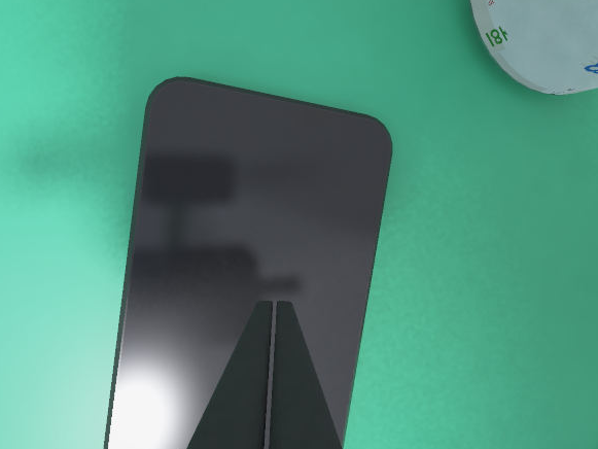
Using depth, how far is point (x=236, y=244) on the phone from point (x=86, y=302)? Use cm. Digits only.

4.7

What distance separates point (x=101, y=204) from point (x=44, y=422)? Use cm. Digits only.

6.7

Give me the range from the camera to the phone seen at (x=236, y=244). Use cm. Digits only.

12.1

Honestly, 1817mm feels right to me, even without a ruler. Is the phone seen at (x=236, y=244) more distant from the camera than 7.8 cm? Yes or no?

yes

